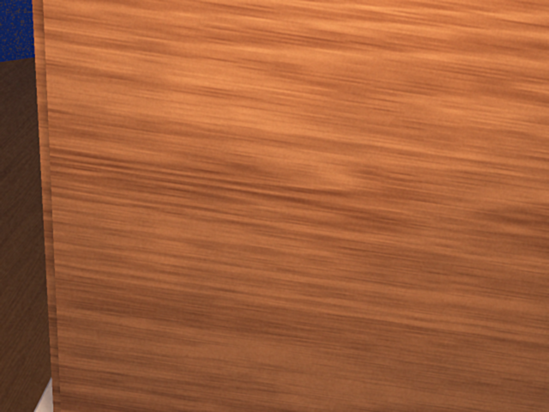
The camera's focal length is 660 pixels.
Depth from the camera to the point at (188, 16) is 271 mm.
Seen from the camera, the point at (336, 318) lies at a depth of 344 mm.
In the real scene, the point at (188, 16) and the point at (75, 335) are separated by 189 mm, point to point.
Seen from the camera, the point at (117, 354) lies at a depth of 366 mm.
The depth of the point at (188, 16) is 271 mm.
